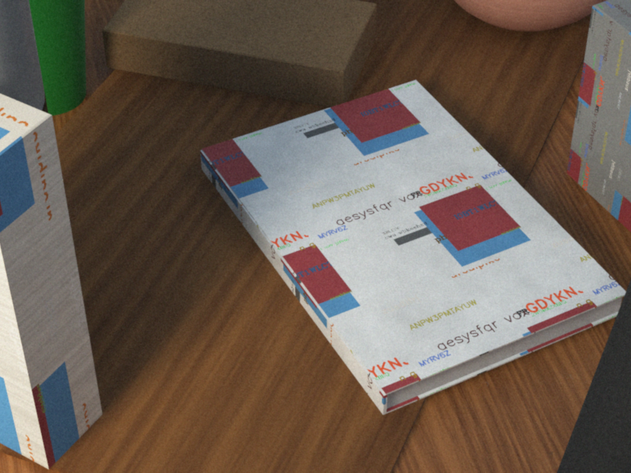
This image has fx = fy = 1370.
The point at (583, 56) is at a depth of 94.3 cm.
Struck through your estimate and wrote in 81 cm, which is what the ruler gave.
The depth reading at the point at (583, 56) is 81 cm.
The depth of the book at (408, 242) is 67 cm.
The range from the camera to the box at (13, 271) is 51 cm.
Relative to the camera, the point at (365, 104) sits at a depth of 75.3 cm.
